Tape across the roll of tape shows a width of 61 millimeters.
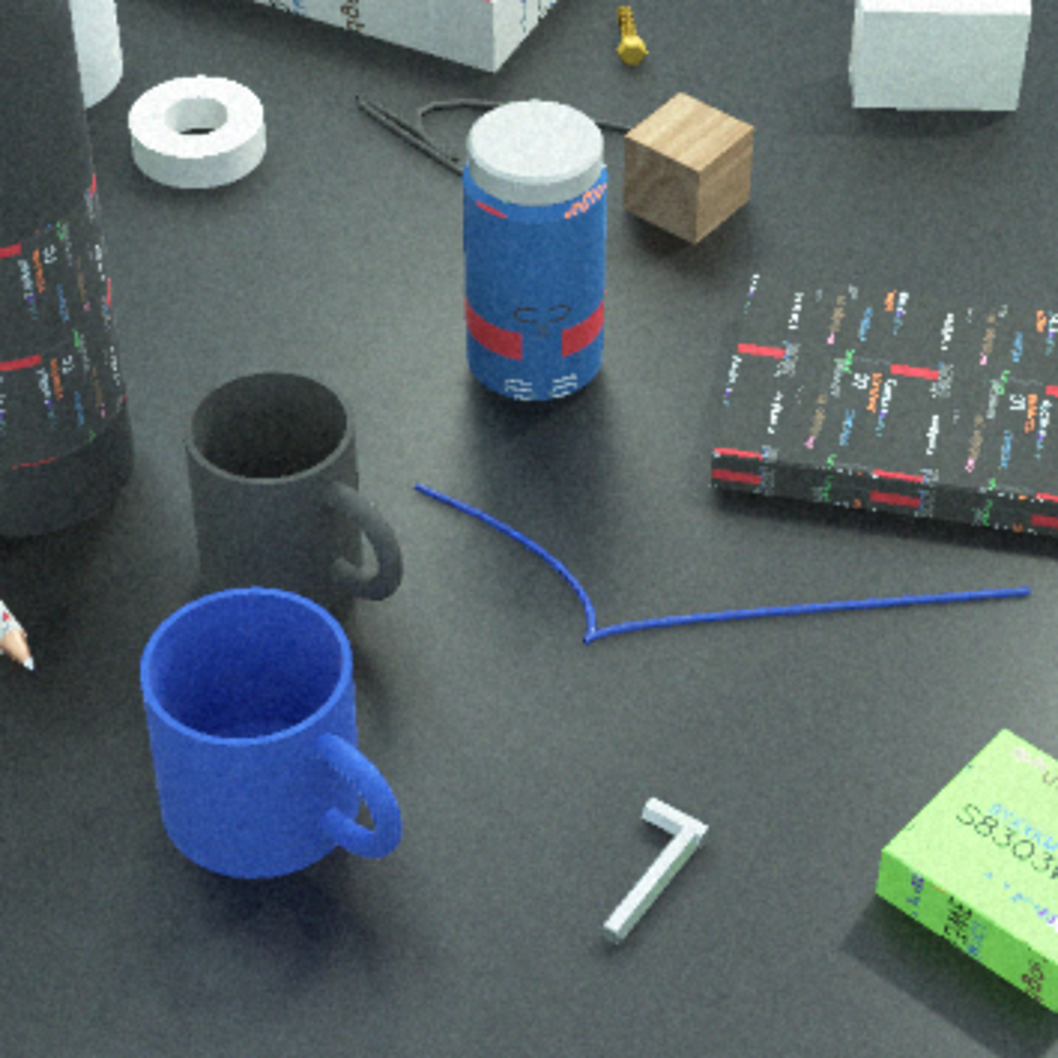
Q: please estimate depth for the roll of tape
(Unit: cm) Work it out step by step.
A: True size: about 6.1 cm (as stated)
Opposite edges: (132, 132), (261, 132)
Size in the image = 261 - 132 = 129 px
Focal length: about 2660 px
Depth = focal length * true size / size in the image = 2660 * 6.1 / 129 = 125.8 cm
